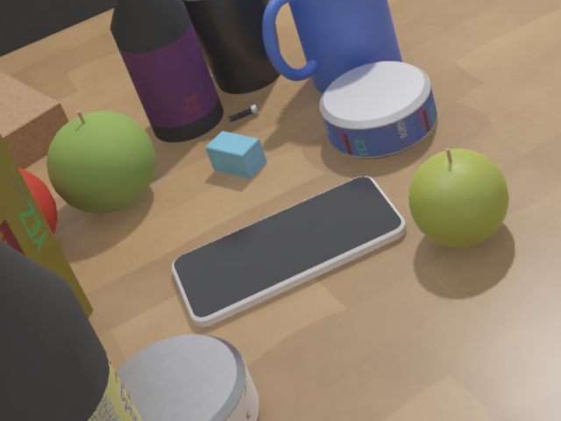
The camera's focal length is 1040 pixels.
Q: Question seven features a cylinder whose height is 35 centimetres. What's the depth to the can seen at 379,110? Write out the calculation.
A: Actual size ≈ 8.2 cm
Opposite edges: (323, 122), (433, 98)
Size in pixels = √((433 − 323)² + (122 − 98)²) = 113 px
Distance = focal length × actual size ÷ size in pixels = 1040 × 8.2 ÷ 113 = 75.5 cm
